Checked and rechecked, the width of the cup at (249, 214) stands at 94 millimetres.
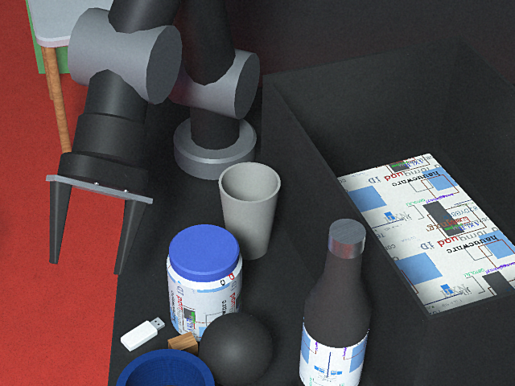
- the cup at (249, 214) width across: 94 millimetres
